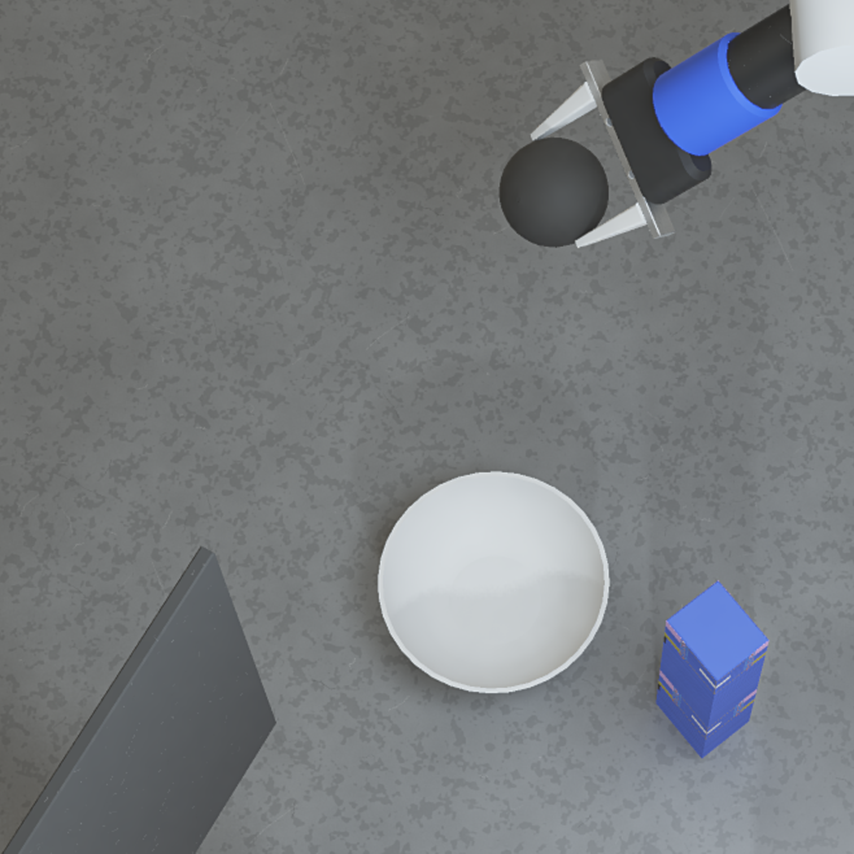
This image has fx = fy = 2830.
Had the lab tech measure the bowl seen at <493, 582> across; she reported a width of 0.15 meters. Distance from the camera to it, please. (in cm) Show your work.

True size ≈ 15.0 cm, as given
Edge pixels: (413, 662), (573, 502)
Size in pixels = √((573 − 413)² + (662 − 502)²) = 226 px
Depth = focal length × true size ÷ size in pixels = 2830 × 15.0 ÷ 226 = 187.8 cm
